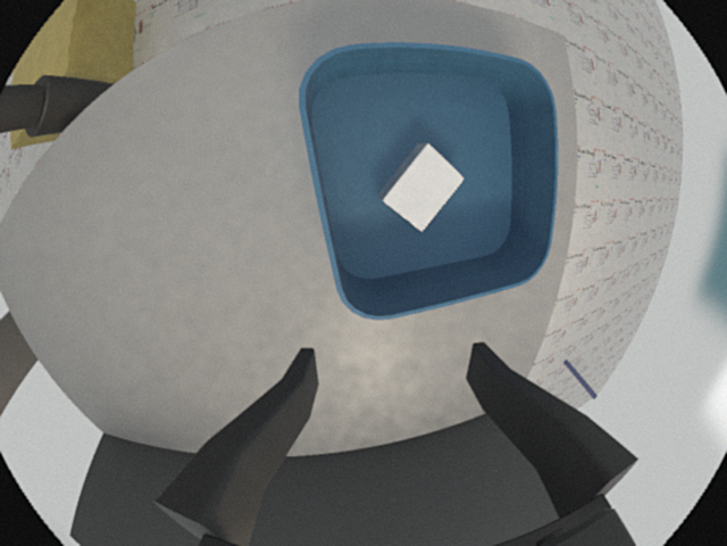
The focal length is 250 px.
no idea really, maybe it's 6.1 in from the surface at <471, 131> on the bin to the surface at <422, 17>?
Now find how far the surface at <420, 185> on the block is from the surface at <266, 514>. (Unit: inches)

24.4 in

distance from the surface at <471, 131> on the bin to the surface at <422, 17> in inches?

Around 5 in.

